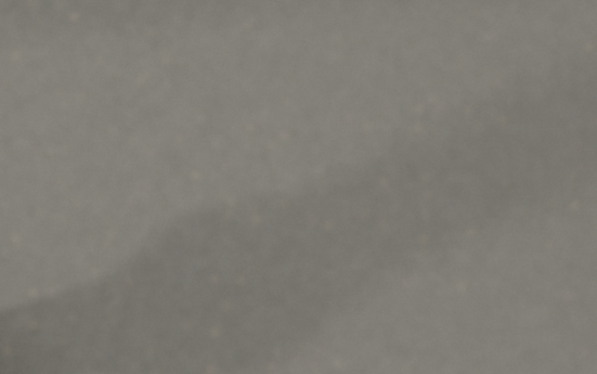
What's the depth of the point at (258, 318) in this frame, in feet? 5.7
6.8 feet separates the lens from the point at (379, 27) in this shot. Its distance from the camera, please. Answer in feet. 6.8
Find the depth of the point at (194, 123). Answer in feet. 6.6
